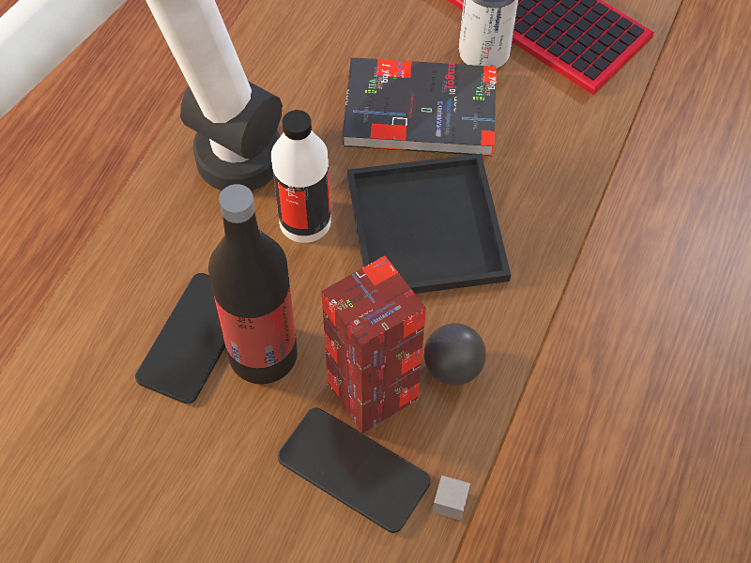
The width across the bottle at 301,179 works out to 5.9 cm.
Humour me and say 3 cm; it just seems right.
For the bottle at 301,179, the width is 5.9 cm.
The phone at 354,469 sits 119.2 cm from the camera.
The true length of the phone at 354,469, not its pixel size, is 15.1 cm.
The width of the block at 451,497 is 2.9 cm.
